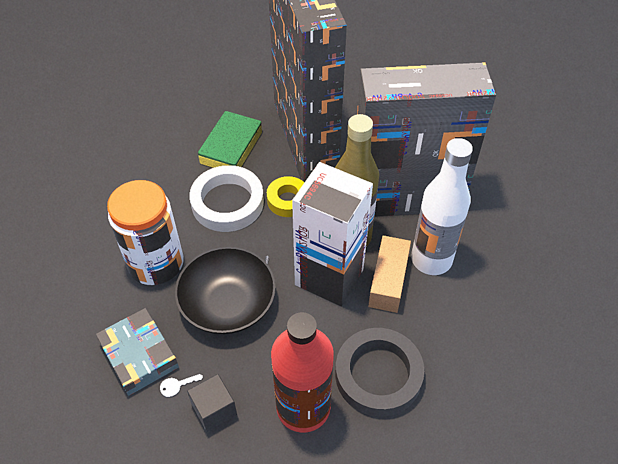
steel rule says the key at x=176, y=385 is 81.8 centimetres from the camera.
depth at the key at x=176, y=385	81.8 centimetres
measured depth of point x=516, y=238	94.4 centimetres
